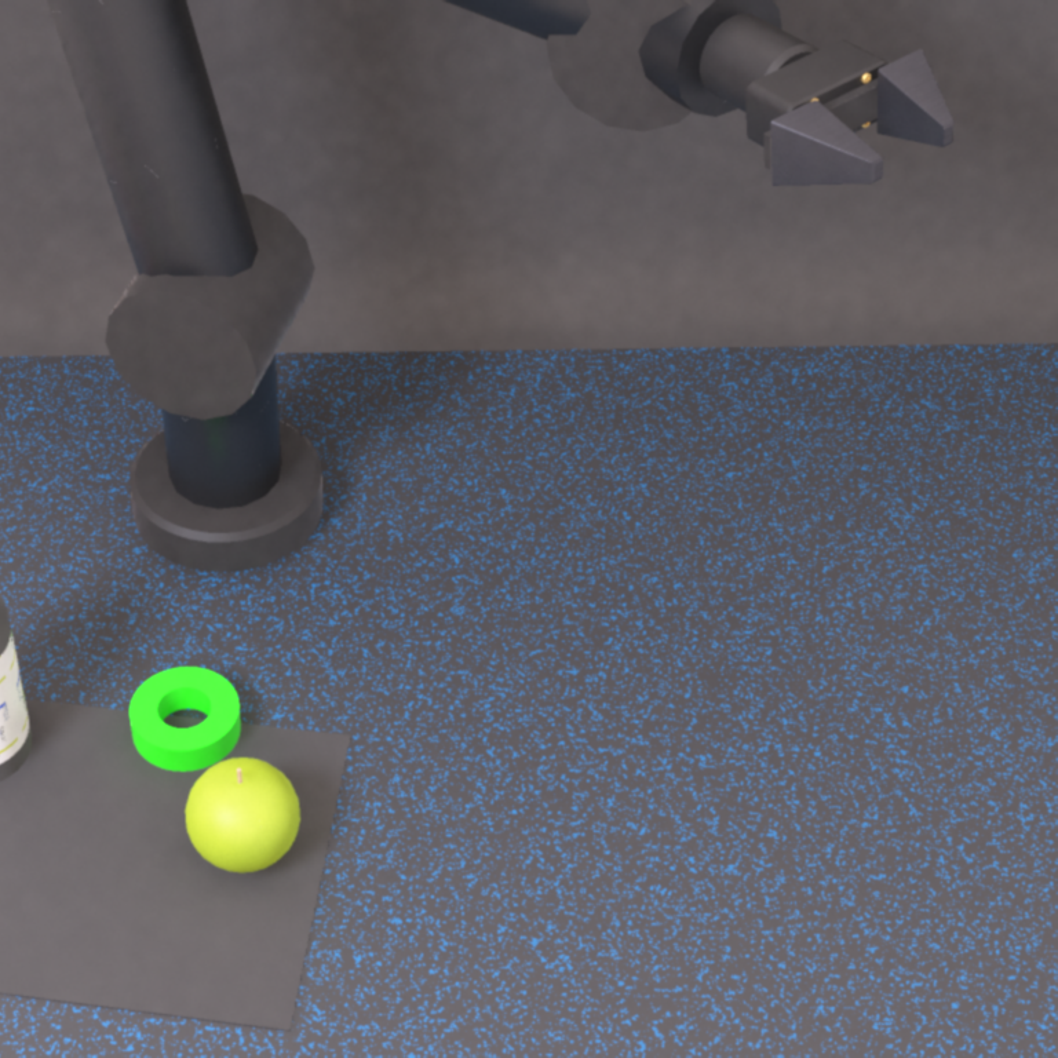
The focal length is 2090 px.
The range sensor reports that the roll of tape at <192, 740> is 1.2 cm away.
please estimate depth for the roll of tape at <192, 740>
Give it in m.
About 1.2 metres, going by the photo. Is 1.2 cm a typo?
